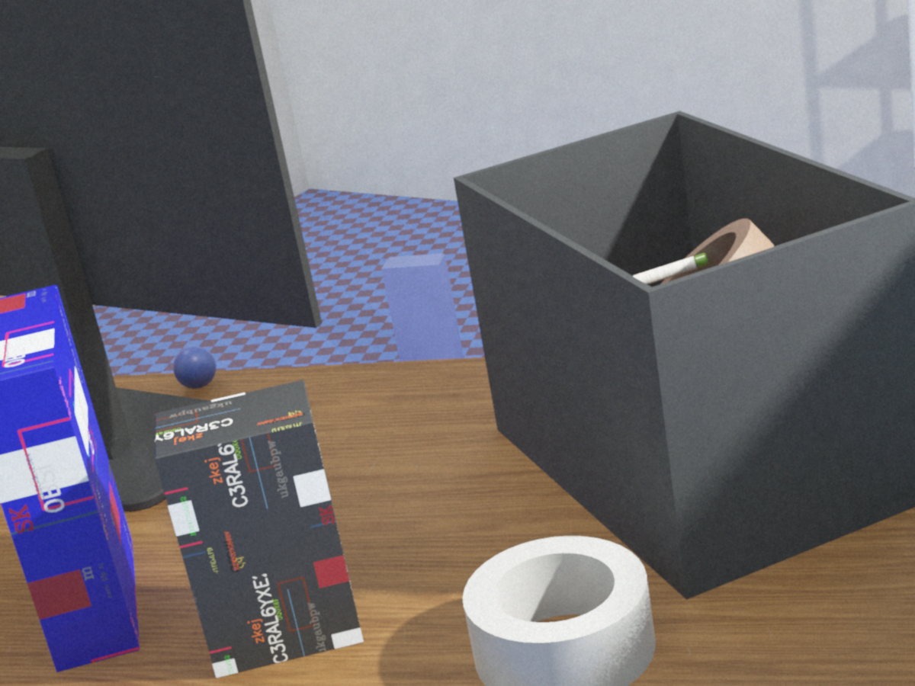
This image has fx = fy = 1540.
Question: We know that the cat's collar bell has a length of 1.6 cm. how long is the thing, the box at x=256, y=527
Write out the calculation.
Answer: Depth ≈ 100.8 cm
Opposite edges: (224, 397), (284, 661)
Size in pixels = √((284 - 224)² + (661 - 397)²) = 271 px
Physical size = depth × size in pixels / focal length = 100.8 × 271 / 1540 = 17.7 cm
